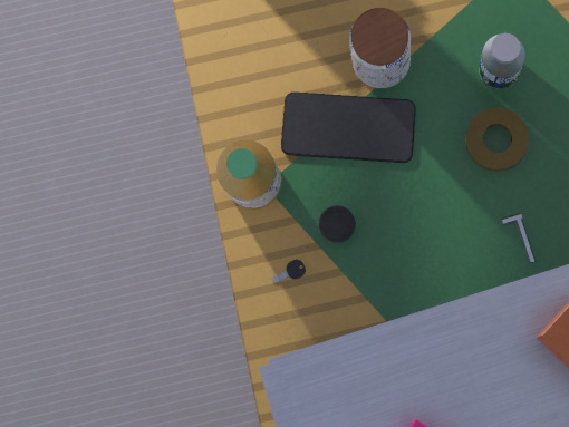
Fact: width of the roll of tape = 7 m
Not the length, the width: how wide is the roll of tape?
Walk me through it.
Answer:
7 m can't be right, so I'll go by the picture.
Depth ≈ 186.8 cm
Endpoints: (465, 139), (528, 139)
Span in the image = 528 - 465 = 63 px
Focal length ≈ 1730 px
Real span = depth · span in the image / focal length = 186.8 · 63 / 1730 = 6.8 cm
